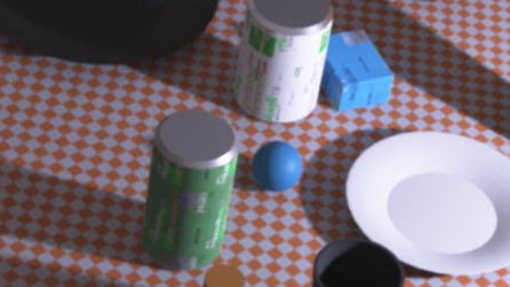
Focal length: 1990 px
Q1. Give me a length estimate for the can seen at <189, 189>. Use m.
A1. 0.13 m

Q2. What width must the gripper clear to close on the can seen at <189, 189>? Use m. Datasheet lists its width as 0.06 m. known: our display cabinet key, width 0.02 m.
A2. 0.06 m

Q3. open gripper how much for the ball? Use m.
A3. 0.04 m

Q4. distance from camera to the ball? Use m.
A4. 1.56 m

